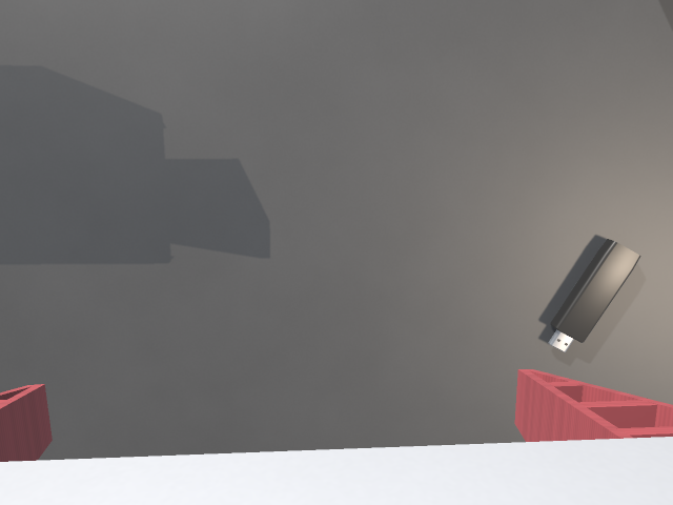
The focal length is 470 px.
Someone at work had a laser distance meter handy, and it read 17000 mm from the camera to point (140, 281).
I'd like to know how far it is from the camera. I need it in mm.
About 192 mm, going by the photo. Is 17000 mm a typo?
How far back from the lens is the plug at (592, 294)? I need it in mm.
189 mm
